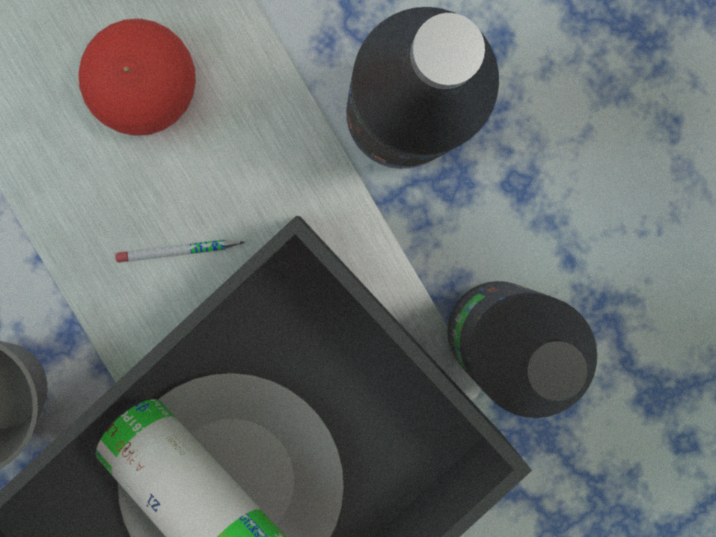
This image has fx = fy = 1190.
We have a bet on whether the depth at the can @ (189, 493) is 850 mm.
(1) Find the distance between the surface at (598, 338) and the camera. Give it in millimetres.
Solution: 808
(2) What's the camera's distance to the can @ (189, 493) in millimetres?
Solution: 707
